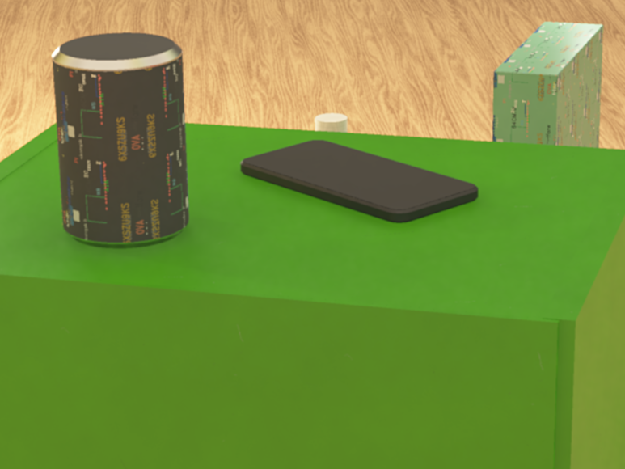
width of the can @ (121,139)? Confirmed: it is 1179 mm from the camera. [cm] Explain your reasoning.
Distance from the camera = 117.9 cm (as stated)
Edge pixels: (58, 143), (185, 137)
Size in pixels = sqrt((185 - 58)^2 + (143 - 137)^2) = 127 px
Focal length ≈ 2070 px
Physical size = distance from the camera * size in pixels / focal length = 117.9 * 127 / 2070 = 7.2 cm
